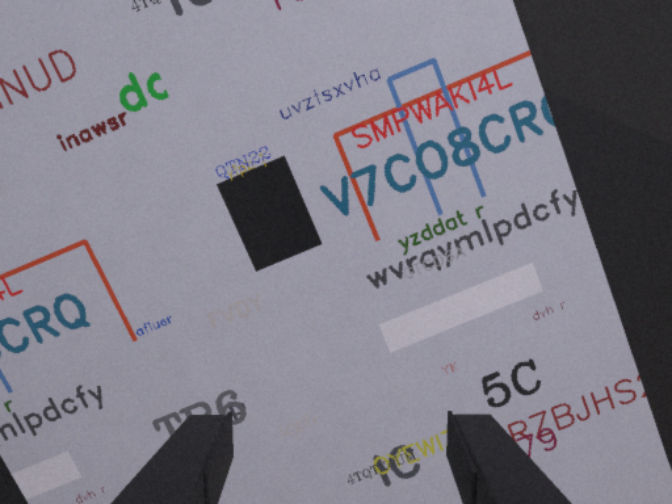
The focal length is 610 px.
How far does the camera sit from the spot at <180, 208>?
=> 7.6 inches.
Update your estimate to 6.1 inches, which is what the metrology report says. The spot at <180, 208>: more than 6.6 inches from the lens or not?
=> No.
